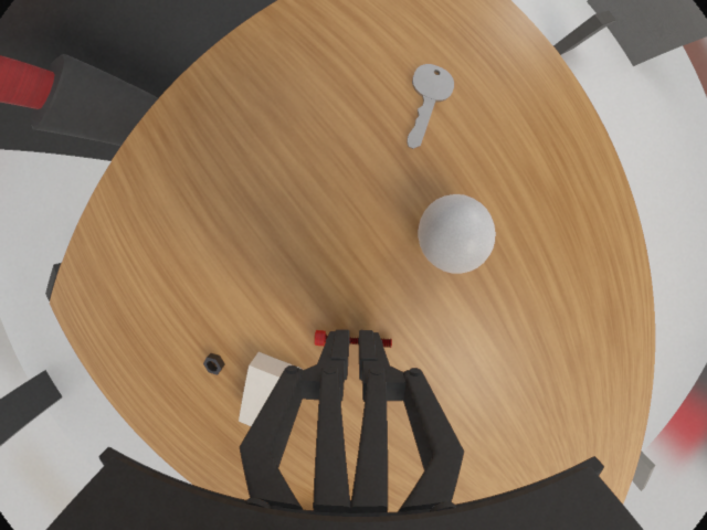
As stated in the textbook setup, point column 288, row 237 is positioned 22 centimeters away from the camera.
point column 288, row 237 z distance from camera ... 22 centimeters
